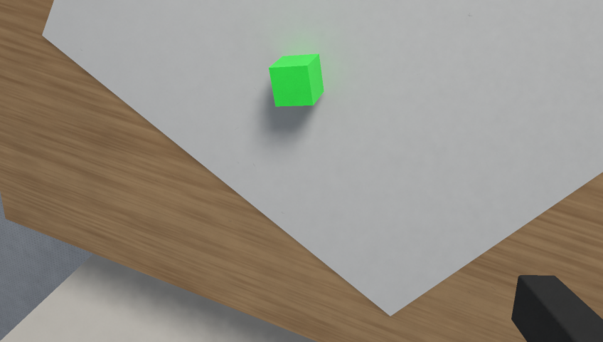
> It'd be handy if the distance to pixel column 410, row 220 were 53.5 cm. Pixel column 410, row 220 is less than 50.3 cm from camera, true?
Yes.
